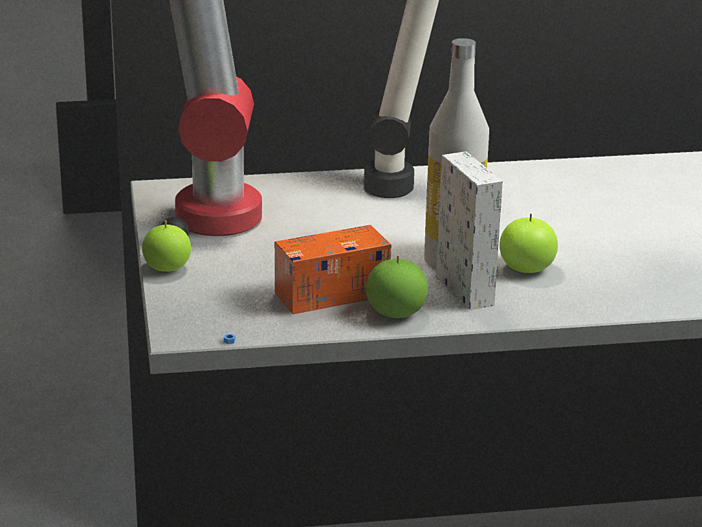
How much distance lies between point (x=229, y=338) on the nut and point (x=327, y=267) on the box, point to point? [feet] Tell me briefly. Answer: Roughly 0.5 feet in a straight line.
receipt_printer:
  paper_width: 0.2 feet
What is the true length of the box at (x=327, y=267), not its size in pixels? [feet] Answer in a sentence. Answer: It comes to about 0.5 feet.
